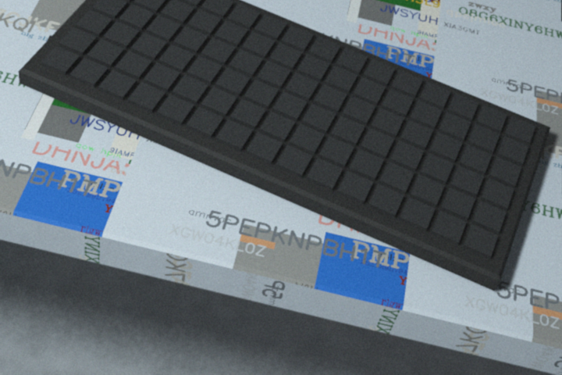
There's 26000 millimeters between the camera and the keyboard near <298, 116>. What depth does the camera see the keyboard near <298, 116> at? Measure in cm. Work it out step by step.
26000 millimeters can't be right, so I'll go by the picture.
Physical size ≈ 29.9 cm
Edge pixels: (73, 12), (523, 209)
Size in the image = √((523 − 73)² + (209 − 12)²) = 491 px
Focal length ≈ 970 px
Depth = focal length × physical size / size in the image = 970 × 29.9 / 491 = 59.1 cm
